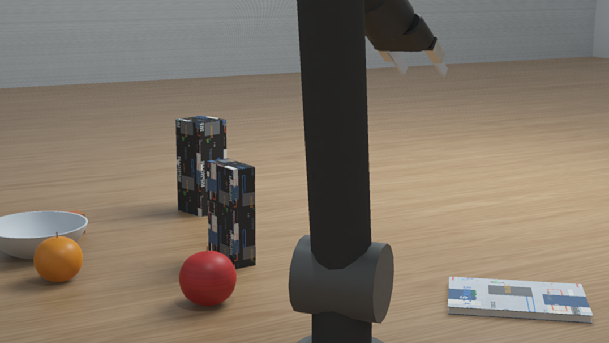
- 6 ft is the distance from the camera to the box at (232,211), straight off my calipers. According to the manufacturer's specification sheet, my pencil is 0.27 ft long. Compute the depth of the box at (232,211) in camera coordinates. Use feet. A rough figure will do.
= 6
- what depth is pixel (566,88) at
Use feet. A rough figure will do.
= 15
